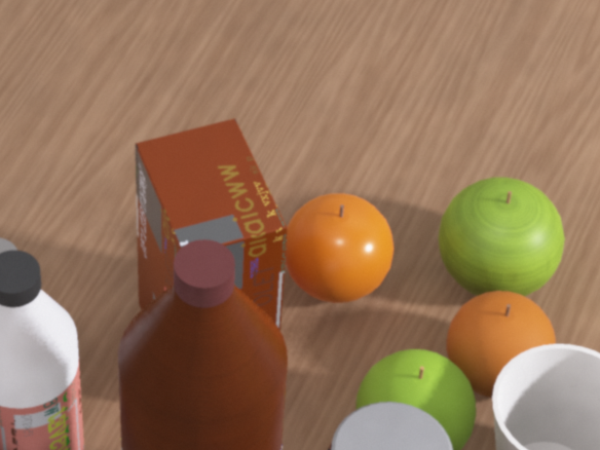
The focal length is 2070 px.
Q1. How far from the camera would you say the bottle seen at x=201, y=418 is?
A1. 1.043 metres.

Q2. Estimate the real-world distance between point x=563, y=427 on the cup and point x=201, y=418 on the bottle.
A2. 0.346 metres.

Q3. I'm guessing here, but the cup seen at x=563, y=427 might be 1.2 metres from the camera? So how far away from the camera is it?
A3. 1.313 metres.

